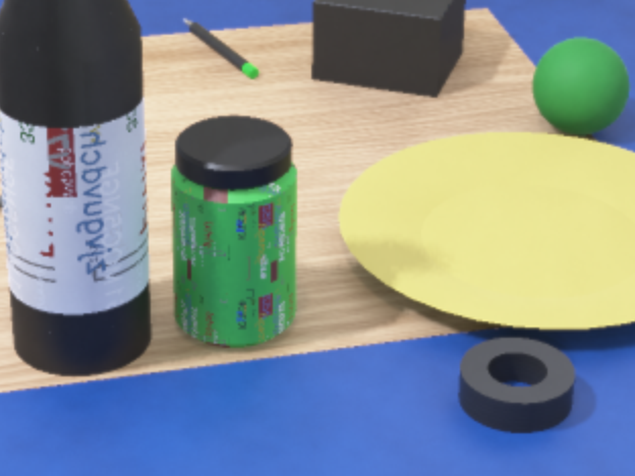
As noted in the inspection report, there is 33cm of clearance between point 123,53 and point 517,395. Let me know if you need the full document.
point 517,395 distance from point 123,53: 33cm.
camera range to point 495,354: 118.9cm.
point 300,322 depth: 126.2cm.
